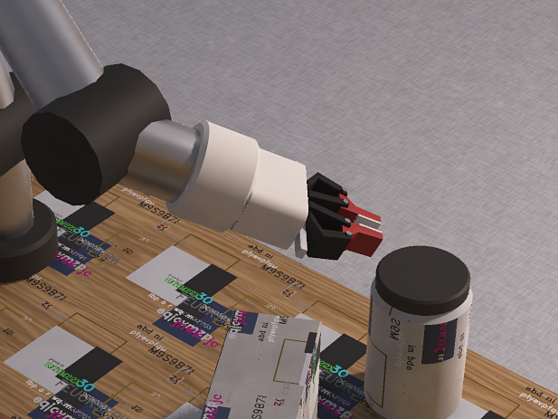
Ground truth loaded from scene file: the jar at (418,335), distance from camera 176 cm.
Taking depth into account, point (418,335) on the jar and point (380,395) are 10 cm apart.
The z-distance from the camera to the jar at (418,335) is 176 cm.
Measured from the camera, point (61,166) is 158 cm away.
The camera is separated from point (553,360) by 328 cm.
